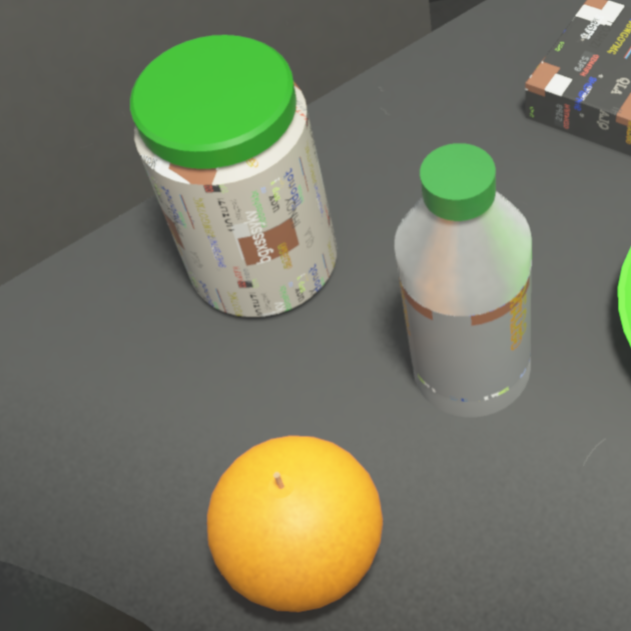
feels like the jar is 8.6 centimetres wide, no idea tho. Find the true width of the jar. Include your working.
Distance from the camera: about 52.5 cm
Edges: (161, 206), (313, 144)
Size in pixels = sqrt((313 - 161)^2 + (206 - 144)^2) = 164 px
Focal length: about 1130 px
Real size = distance from the camera * size in pixels / focal length = 52.5 * 164 / 1130 = 7.6 cm
